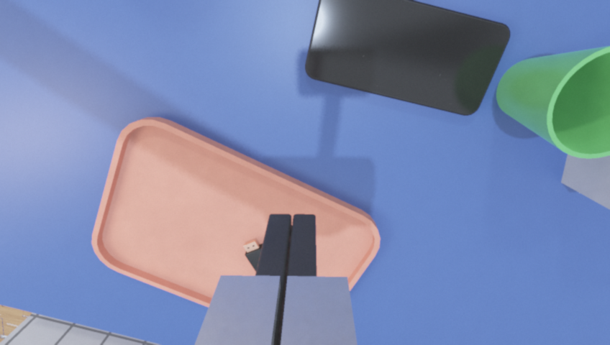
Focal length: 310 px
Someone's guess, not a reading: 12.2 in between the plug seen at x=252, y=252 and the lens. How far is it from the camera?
12.5 in
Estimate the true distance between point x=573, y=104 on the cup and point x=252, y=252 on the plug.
12 in
